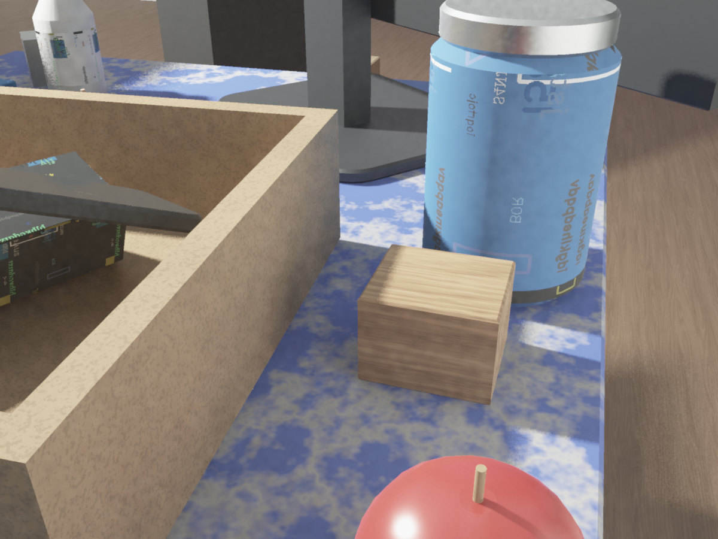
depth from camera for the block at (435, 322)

274 millimeters

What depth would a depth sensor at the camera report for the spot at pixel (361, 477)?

254 millimeters

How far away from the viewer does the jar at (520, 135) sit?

300 millimeters

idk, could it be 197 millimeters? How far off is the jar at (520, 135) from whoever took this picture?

300 millimeters

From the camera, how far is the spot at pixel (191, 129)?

386 millimeters

